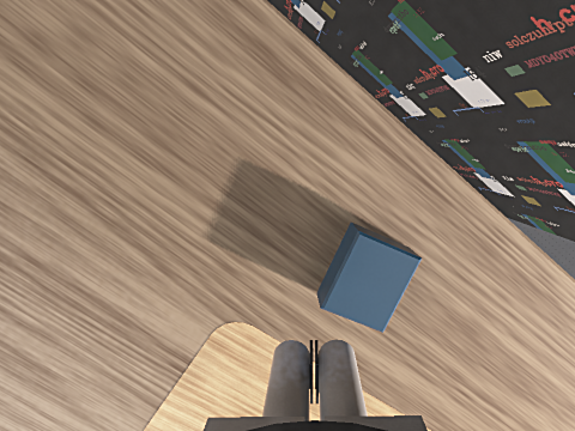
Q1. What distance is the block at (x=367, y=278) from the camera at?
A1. About 17.3 cm from the camera.

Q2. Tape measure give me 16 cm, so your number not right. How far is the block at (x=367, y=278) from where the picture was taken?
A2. I'll go with the given 16 cm.

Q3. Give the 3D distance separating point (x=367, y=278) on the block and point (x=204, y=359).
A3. I get 9 cm.

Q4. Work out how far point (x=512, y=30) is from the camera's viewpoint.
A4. That's 34.5 cm.

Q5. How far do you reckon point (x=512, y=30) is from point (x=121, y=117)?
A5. Straight line: 36.4 cm.

